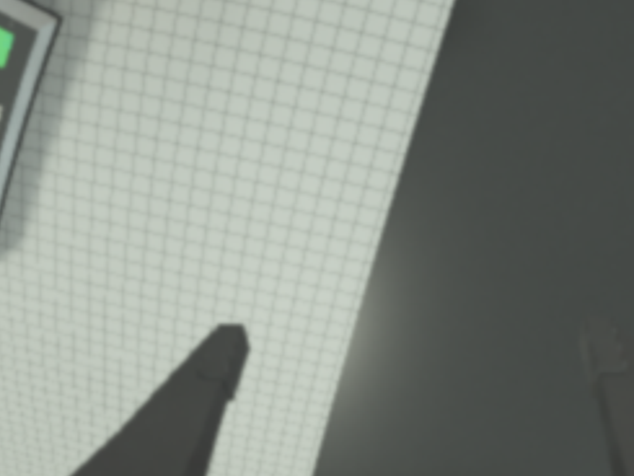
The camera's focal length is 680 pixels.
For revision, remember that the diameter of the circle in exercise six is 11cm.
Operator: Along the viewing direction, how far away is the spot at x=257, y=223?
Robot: 26.3cm
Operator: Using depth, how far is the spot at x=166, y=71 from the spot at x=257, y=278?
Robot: 9cm
